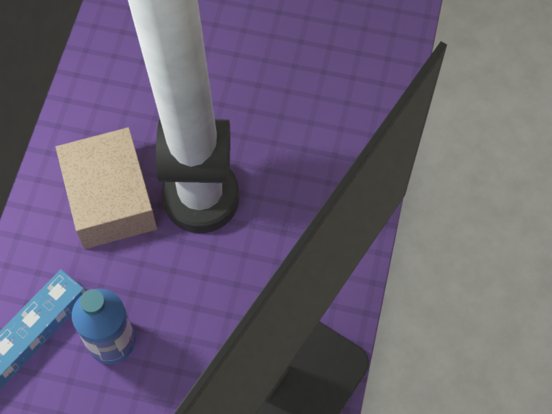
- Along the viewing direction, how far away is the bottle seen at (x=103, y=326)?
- 1302 millimetres.
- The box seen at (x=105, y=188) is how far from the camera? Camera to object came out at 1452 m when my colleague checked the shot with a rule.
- That 1452 m doesn't fit this picture. I'd estimate 1452 millimetres.
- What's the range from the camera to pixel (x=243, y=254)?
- 1485 millimetres.
